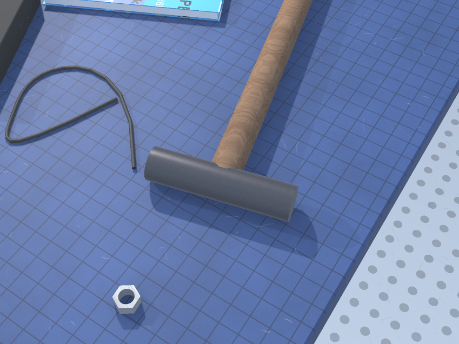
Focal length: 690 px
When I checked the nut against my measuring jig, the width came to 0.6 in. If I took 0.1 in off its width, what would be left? 0.5 in
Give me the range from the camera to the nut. approximately 15.3 in
